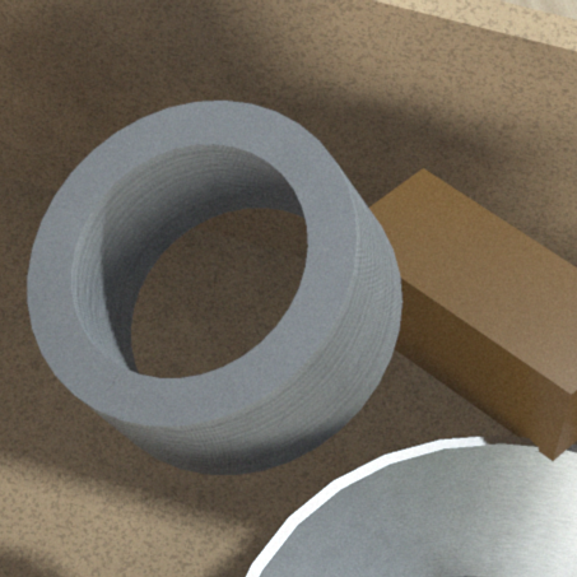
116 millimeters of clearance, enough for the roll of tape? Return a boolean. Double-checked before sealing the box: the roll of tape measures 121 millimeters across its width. False.
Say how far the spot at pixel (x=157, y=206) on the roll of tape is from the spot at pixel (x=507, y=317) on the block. I get 121 millimeters.
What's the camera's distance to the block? The depth is 675 millimeters.
